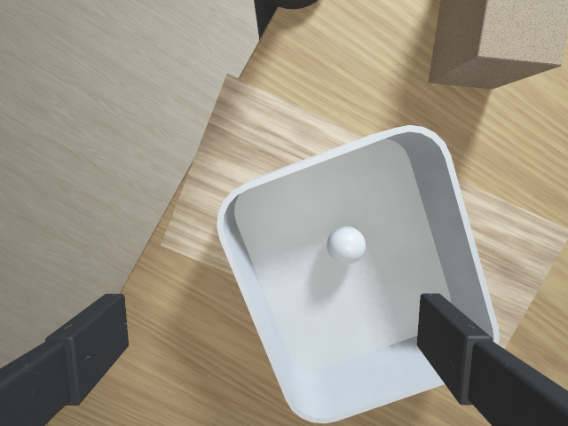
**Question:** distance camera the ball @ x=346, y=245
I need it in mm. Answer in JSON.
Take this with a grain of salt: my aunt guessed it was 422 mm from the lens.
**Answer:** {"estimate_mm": 328}

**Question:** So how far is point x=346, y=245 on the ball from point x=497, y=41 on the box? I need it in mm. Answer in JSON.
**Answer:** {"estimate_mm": 217}

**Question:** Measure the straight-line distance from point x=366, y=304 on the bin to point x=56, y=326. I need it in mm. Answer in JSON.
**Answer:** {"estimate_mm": 1523}

